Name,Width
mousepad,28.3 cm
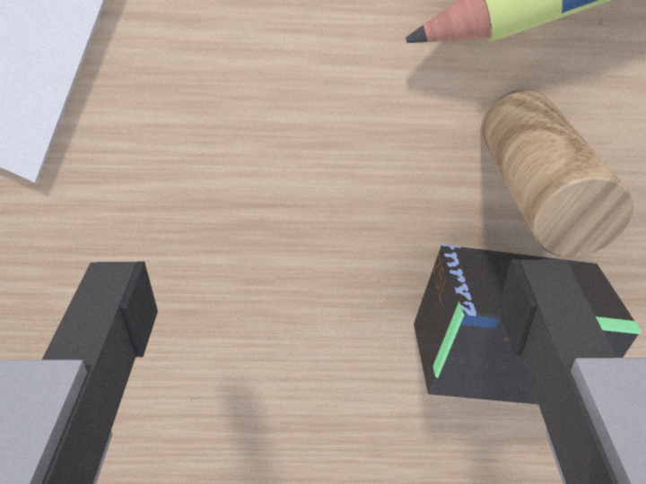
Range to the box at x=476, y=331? 18.9 cm.
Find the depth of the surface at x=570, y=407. 11.7 cm.
